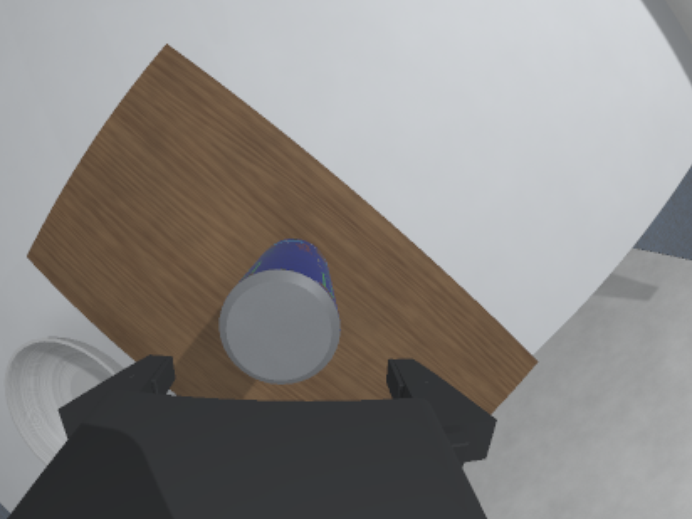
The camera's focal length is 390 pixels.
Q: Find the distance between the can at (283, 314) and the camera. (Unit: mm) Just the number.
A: 161
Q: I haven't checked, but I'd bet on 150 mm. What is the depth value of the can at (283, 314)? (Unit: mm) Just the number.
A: 161
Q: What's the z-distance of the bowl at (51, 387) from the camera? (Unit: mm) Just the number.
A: 279
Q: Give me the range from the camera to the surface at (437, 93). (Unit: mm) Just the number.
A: 282
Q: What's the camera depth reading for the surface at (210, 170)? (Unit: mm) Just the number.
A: 276
